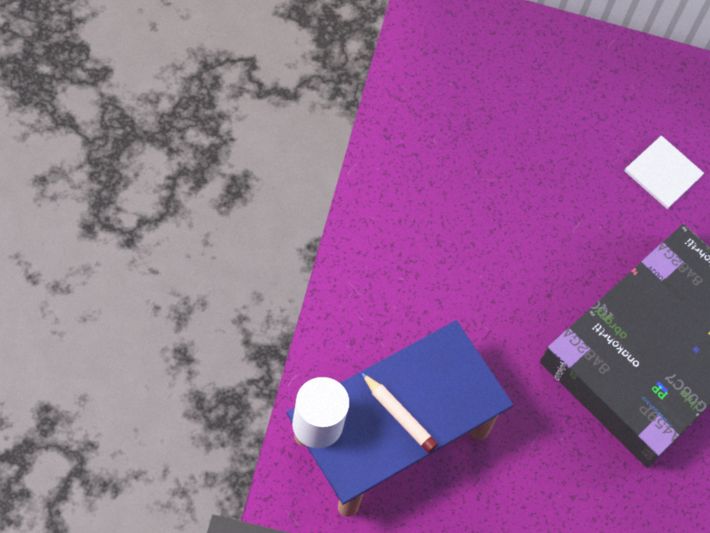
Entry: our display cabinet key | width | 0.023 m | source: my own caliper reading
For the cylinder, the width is 0.06 m.
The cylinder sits 1.65 m from the camera.
